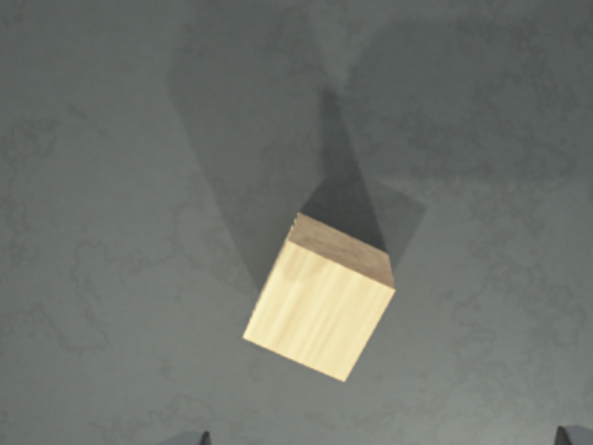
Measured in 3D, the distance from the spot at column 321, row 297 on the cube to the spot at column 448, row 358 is 8.2cm.
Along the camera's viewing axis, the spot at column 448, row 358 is 24.6cm out.
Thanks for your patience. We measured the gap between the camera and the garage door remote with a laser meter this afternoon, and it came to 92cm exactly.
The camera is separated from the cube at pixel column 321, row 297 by 20cm.
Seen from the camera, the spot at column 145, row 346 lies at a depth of 25.8cm.
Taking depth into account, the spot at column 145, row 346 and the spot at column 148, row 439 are 5.5cm apart.
